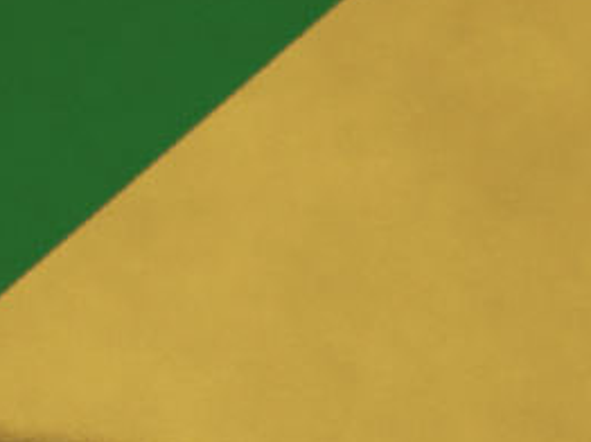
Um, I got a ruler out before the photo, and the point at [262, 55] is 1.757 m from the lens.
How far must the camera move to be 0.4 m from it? 1.357 m.
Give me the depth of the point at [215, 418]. 0.283 m.
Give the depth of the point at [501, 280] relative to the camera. 0.323 m.
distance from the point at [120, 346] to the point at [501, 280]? 0.134 m.
